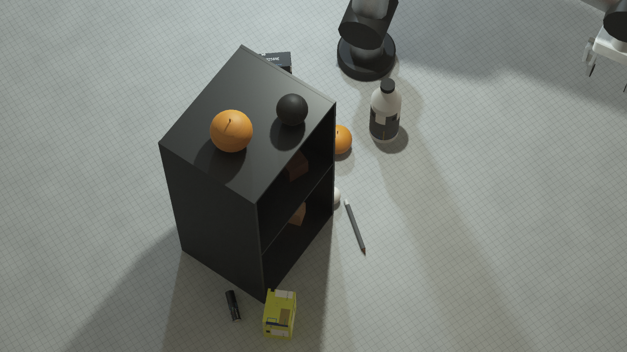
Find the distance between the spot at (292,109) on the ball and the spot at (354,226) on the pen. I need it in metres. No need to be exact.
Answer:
0.5 metres
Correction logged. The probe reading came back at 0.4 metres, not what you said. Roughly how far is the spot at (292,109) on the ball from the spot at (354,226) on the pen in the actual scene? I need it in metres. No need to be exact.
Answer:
0.4 metres
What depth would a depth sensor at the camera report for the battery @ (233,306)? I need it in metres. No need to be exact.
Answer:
2.1 metres
